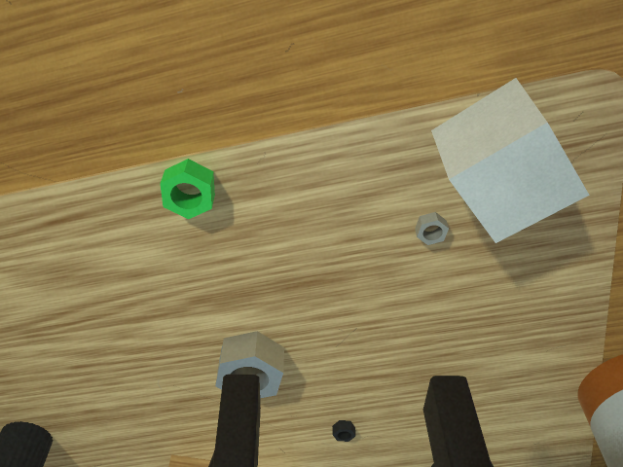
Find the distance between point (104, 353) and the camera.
The camera is 24.7 centimetres from point (104, 353).

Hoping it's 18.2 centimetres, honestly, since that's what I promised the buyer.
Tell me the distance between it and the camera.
Roughly 24.7 centimetres.

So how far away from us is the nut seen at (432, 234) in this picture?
I'd say 20.6 centimetres.

